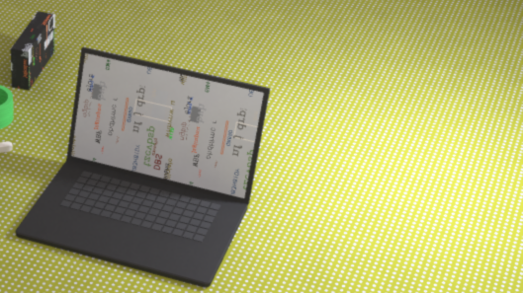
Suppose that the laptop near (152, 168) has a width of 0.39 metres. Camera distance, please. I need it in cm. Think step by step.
Actual size = 39.0 cm (your figure)
Edges: (68, 142), (250, 191)
Size in pixels = √((250 − 68)² + (191 − 142)²) = 188 px
Focal length ≈ 1240 px
Distance from the camera = focal length × actual size ÷ size in pixels = 1240 × 39.0 ÷ 188 = 257.2 cm
